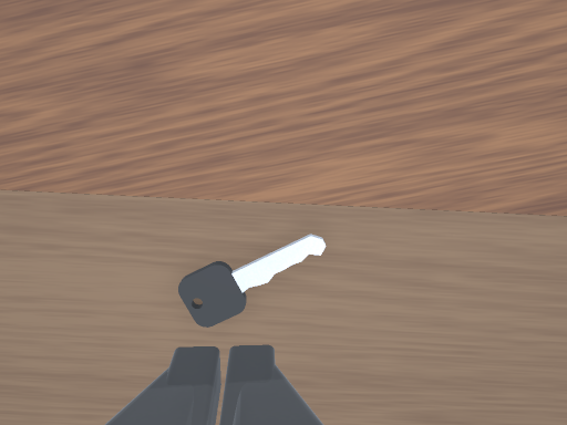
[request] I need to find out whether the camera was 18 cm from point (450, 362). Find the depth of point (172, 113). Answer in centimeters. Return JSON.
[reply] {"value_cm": 16.4}
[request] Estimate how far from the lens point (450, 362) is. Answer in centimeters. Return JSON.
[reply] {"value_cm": 18.4}
